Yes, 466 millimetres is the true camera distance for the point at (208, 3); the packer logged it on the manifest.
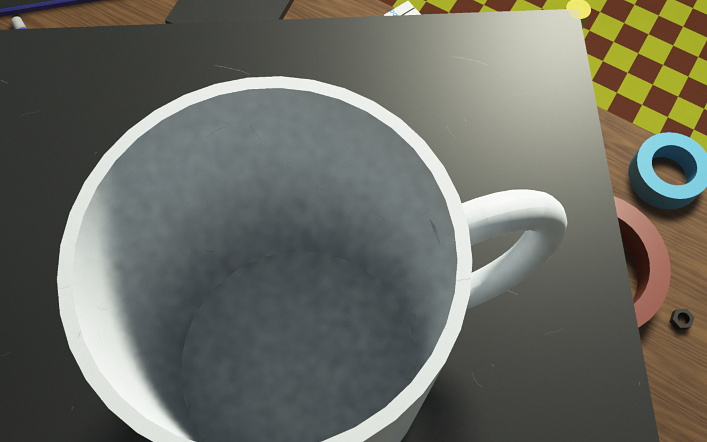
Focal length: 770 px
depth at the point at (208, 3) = 466 millimetres.
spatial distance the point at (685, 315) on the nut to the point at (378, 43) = 251 millimetres.
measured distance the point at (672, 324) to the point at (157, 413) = 326 millimetres.
